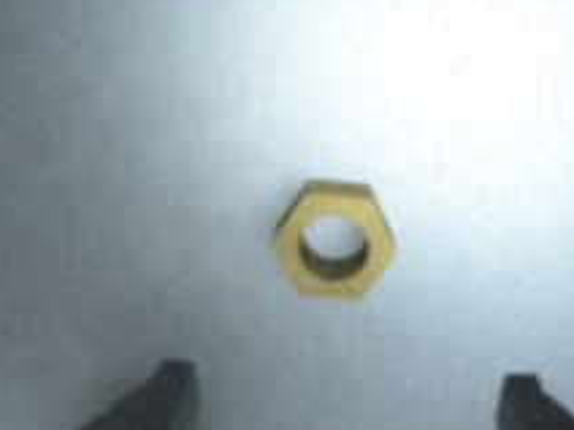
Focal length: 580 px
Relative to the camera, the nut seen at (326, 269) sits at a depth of 8 inches.
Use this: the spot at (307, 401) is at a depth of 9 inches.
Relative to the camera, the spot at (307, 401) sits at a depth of 9 inches.
